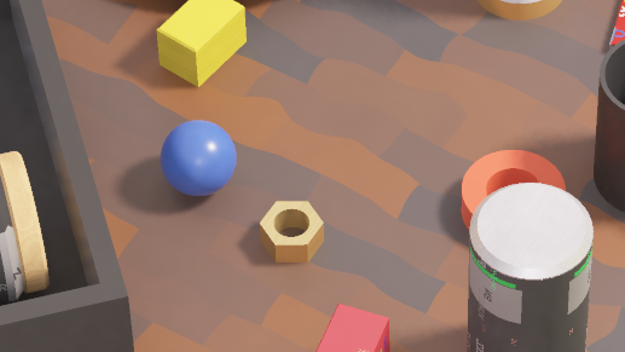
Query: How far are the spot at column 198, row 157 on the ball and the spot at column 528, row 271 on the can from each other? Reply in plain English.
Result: Just about 0.25 m.
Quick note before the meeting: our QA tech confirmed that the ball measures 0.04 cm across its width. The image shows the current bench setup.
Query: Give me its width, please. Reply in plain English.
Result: About 0.04 m, going by the photo. Is 0.04 cm a typo?
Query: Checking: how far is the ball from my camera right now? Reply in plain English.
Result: Roughly 1.87 m.
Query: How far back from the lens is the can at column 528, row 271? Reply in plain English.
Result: Approximately 1.7 m.
